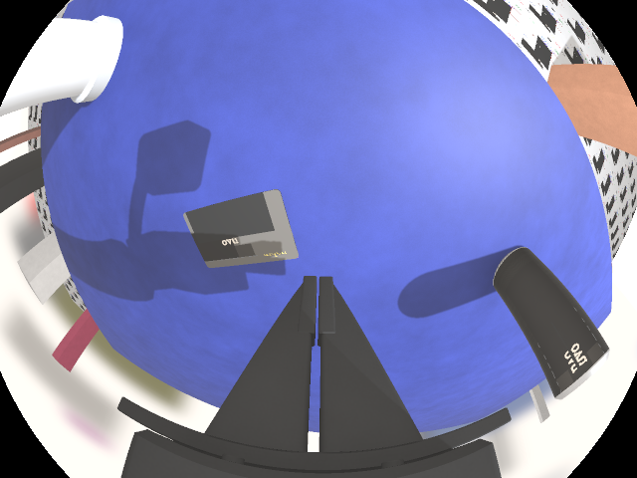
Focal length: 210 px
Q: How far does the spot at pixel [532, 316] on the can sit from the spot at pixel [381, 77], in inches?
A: 7.6 inches.
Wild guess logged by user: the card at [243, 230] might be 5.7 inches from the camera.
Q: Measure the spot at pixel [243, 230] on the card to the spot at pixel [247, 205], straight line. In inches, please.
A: 0.8 inches.
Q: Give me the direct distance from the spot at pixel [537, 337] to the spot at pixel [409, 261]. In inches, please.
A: 4.9 inches.
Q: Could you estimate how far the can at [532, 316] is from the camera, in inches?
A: 3.7 inches.
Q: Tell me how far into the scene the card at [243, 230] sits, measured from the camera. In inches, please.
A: 5.9 inches.
